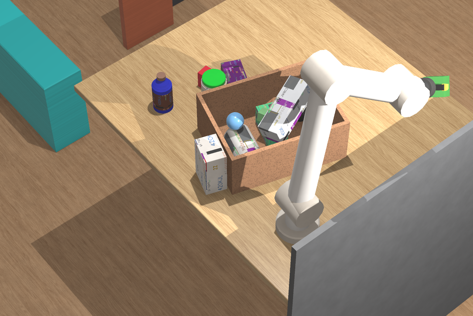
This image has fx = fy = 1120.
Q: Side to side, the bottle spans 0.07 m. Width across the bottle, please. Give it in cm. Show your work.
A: Real span = 7.0 cm (as stated)
Answer: 7.0 cm
